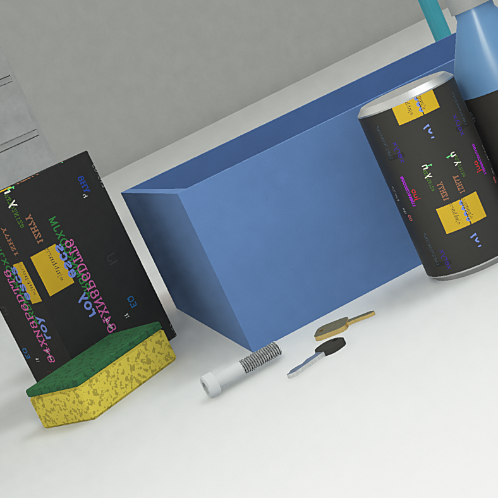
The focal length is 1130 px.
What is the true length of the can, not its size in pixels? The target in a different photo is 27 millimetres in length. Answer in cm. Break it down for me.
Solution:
Distance from the camera ~ 70.5 cm
Edges: (401, 86), (480, 270)
Apparent size = sqrt((480 - 401)**2 + (270 - 86)**2) = 200 px
Actual size = distance from the camera * apparent size / focal length = 70.5 * 200 / 1130 = 12.5 cm
